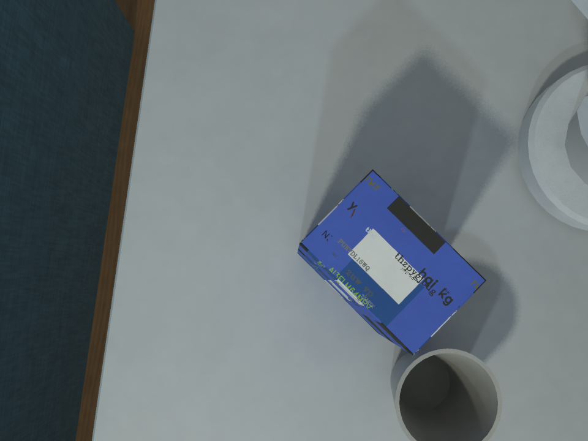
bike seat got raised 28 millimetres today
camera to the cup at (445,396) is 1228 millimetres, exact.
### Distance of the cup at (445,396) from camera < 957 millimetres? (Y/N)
N

